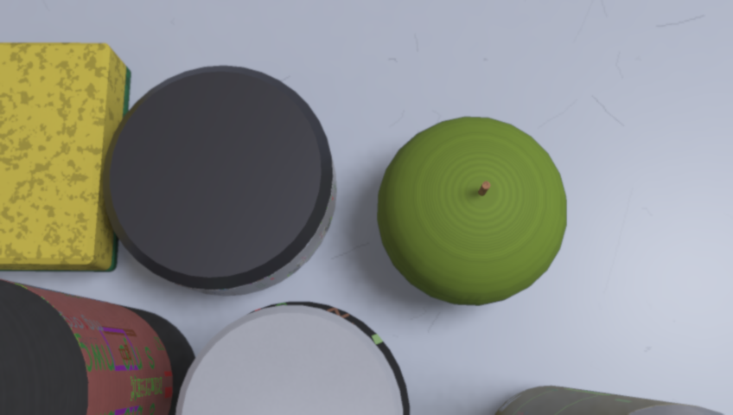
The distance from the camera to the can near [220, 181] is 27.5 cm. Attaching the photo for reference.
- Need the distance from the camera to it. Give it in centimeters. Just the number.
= 27.5
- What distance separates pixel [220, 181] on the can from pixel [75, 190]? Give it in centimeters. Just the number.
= 5.6
